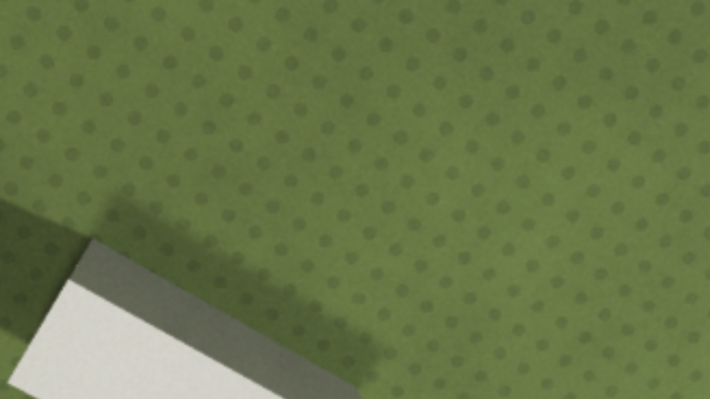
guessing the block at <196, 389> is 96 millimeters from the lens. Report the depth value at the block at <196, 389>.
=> 223 millimeters.
